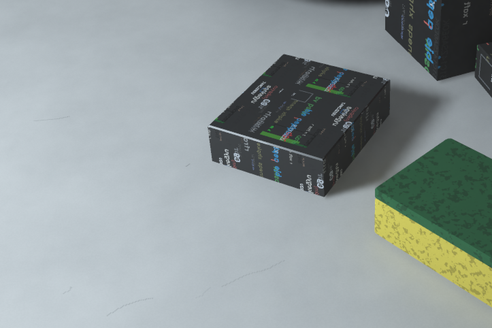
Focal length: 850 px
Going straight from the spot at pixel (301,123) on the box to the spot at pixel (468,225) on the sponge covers 125 mm.
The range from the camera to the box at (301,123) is 494 mm.
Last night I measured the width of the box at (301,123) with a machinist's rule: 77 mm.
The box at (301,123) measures 77 mm across.
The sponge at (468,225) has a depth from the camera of 372 mm.
